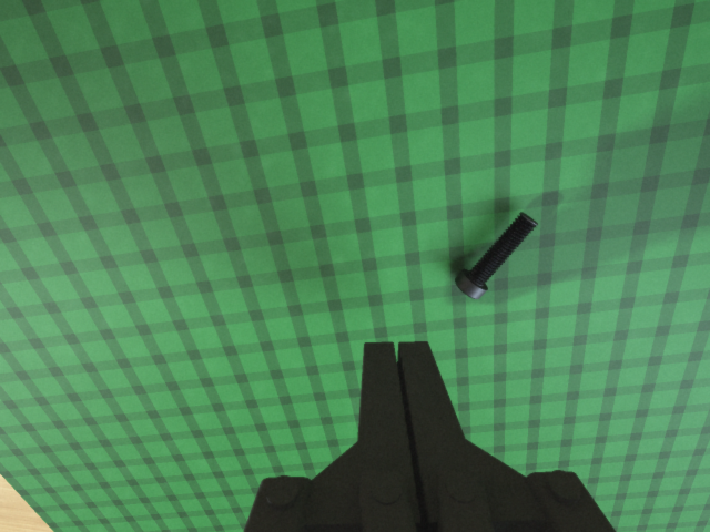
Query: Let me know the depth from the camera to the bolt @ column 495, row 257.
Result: The camera is 0.095 m from the bolt @ column 495, row 257.
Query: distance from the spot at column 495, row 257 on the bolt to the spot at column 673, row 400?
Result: Around 0.084 m, point to point.
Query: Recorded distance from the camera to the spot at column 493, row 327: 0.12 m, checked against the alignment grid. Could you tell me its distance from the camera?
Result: Based on your figure, 0.12 m.
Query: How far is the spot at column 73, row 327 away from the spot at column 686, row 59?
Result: Straight line: 0.17 m.
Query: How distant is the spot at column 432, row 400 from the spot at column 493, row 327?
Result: It comes to 0.046 m.
